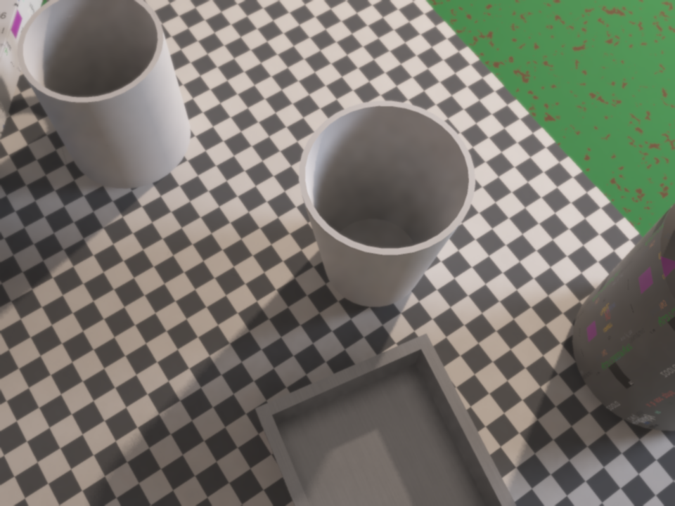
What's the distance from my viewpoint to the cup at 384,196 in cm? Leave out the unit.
43.2
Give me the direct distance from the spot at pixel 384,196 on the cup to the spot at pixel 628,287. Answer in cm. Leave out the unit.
14.6
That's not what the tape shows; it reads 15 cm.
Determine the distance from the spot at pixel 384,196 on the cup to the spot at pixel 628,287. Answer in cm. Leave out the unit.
15
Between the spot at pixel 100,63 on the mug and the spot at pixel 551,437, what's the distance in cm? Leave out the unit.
35.2
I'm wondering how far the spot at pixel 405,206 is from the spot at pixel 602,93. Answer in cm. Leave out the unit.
17.6
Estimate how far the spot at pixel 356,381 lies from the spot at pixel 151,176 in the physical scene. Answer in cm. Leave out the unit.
18.4
